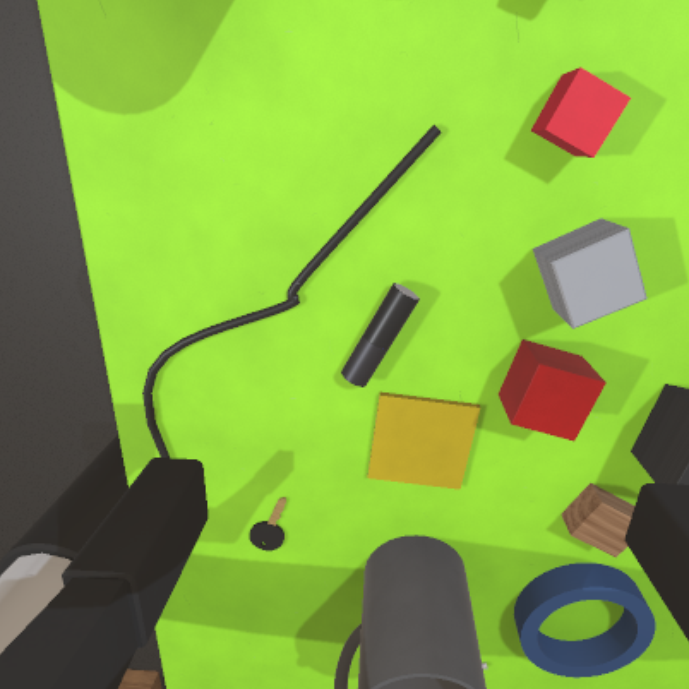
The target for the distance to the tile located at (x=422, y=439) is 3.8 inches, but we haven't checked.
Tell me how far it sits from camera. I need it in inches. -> 13.2 inches
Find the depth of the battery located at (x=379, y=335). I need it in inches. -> 11.8 inches
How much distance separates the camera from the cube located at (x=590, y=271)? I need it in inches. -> 10 inches
